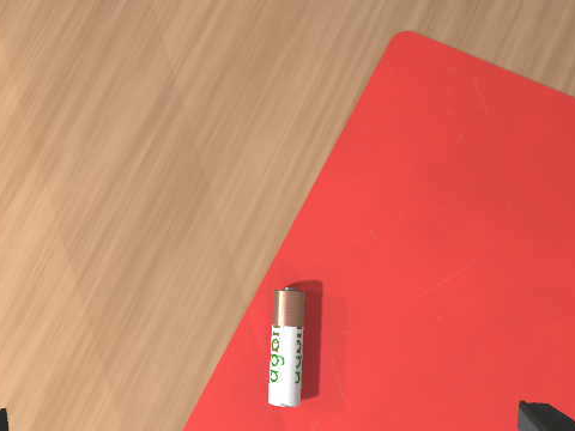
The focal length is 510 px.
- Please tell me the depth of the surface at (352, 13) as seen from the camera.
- 267mm.
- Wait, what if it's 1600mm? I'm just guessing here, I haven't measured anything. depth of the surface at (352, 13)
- 267mm.
